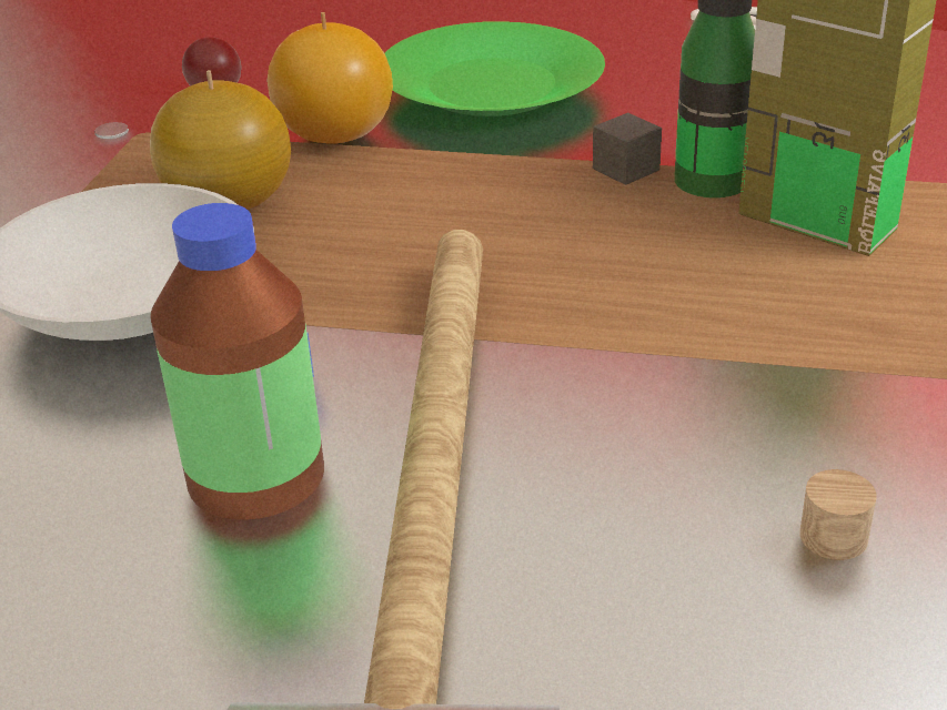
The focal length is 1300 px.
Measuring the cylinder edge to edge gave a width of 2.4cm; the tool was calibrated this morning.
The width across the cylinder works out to 2.4cm.
